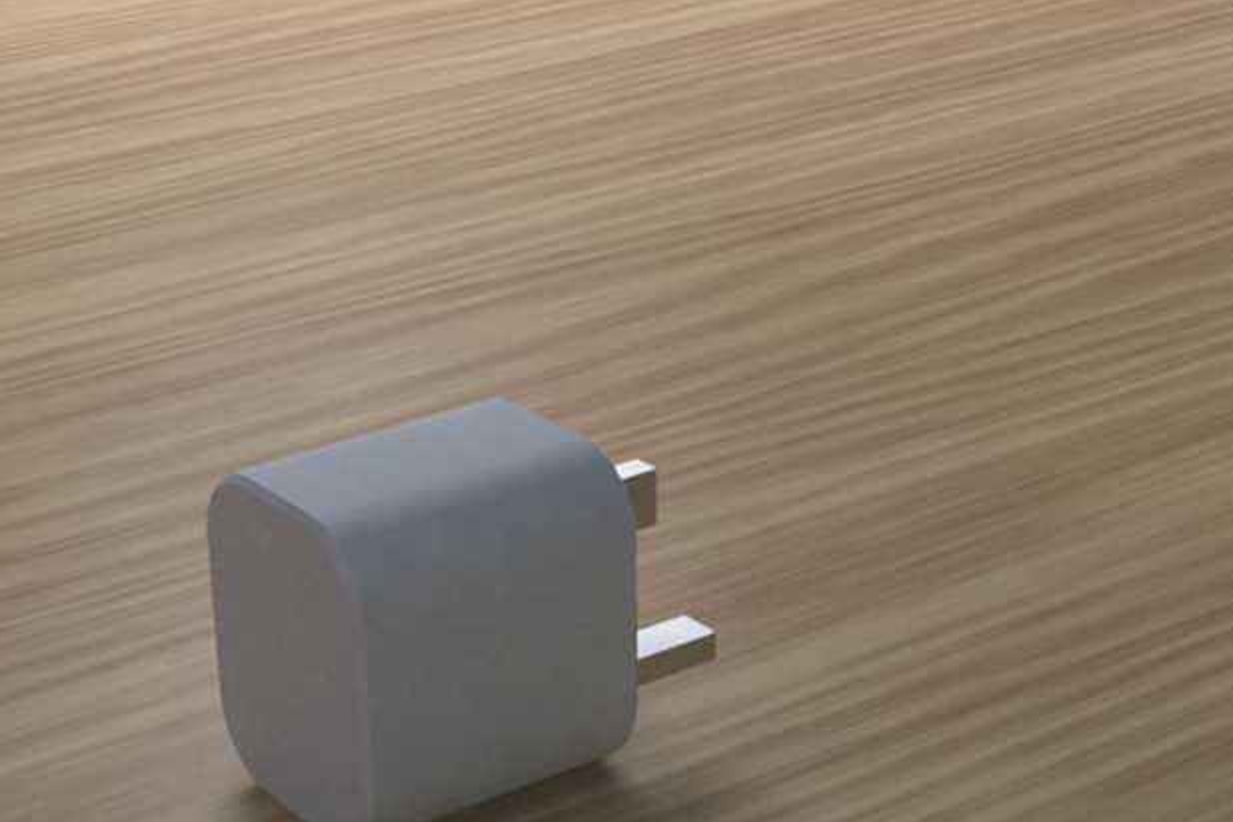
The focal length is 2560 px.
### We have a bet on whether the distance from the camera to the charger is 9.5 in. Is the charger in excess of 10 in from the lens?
Yes

